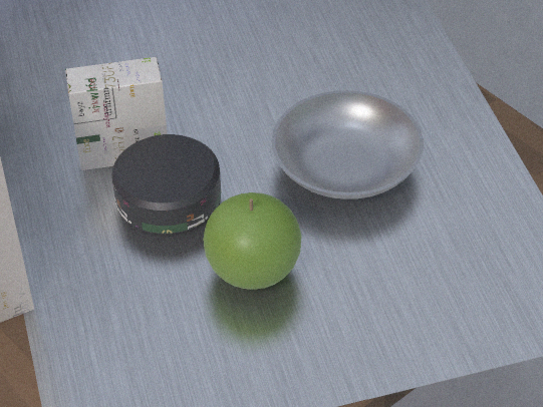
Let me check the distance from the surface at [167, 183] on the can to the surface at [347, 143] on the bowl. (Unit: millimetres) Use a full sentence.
Measured in 3D, the distance from the surface at [167, 183] on the can to the surface at [347, 143] on the bowl is 166 mm.
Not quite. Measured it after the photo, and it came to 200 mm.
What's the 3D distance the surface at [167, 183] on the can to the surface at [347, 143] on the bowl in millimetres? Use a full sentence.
As the crow flies, the surface at [167, 183] on the can to the surface at [347, 143] on the bowl is 200 mm.
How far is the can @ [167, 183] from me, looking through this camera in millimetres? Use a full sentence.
Relative to the camera, the can @ [167, 183] sits at a depth of 1255 mm.
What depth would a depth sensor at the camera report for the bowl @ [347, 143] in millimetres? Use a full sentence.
The distance between the lens and the bowl @ [347, 143] is 1343 mm.
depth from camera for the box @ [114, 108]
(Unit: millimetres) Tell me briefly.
The box @ [114, 108] is at a depth of 1278 mm.
